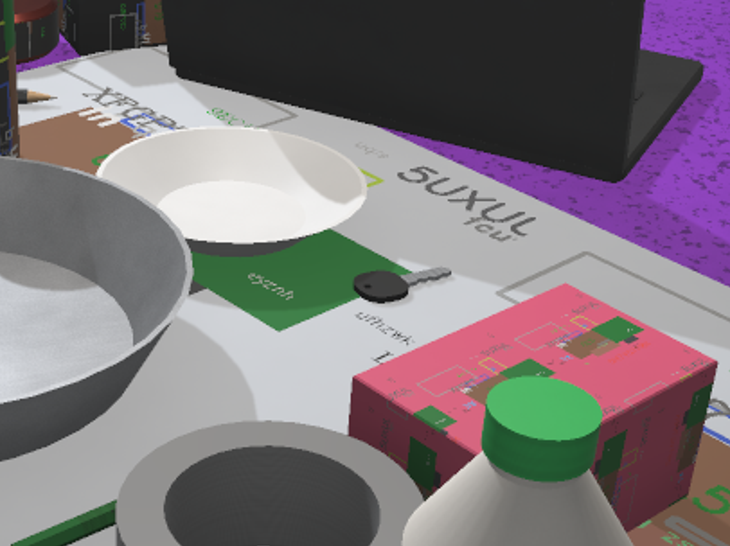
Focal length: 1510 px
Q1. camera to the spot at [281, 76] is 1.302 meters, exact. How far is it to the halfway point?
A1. 0.651 meters

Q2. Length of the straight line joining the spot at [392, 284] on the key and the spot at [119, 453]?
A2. 0.264 meters

